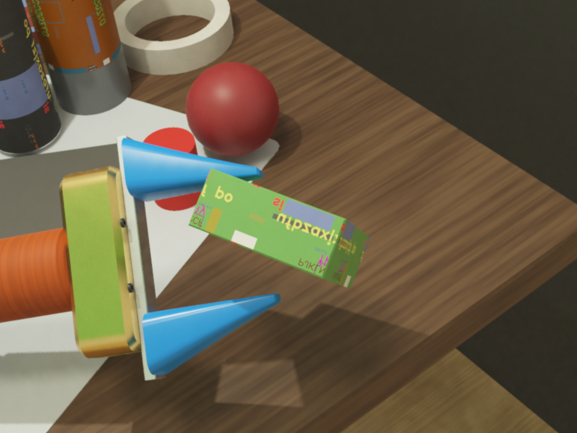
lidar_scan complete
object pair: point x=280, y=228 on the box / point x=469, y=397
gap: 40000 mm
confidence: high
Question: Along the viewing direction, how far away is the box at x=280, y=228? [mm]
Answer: The depth is 461 mm.

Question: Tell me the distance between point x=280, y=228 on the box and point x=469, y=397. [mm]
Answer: I think there's been a mix-up: it looks like 874 mm, not 40000 mm.

